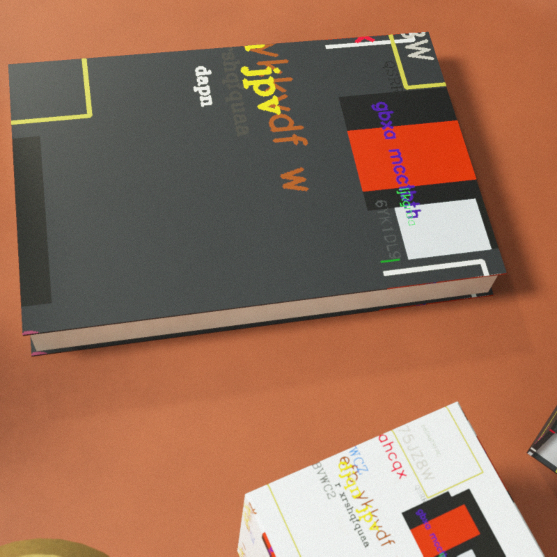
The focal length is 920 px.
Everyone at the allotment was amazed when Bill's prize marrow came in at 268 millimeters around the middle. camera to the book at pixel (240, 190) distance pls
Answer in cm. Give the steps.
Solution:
Actual span ≈ 18.2 cm
Endpoints: (16, 210), (474, 174)
Apparent span = √((474 - 16)² + (210 - 174)²) = 459 px
Distance = focal length · actual span / apparent span = 920 · 18.2 / 459 = 36.5 cm
